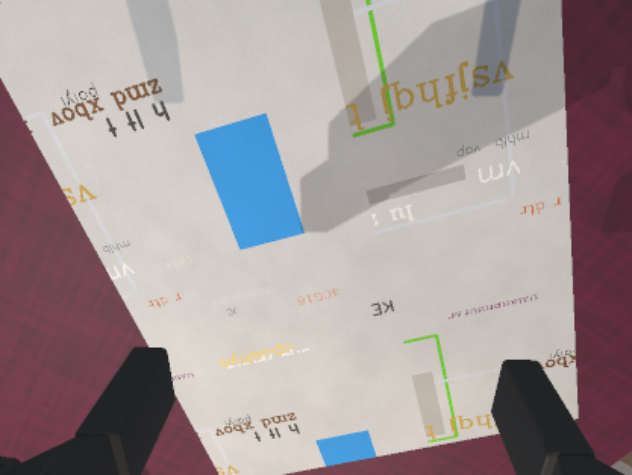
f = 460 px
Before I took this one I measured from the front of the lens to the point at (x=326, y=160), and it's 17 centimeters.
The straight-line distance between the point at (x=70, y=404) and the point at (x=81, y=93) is 14.8 centimeters.
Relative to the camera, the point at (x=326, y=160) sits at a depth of 17 centimeters.
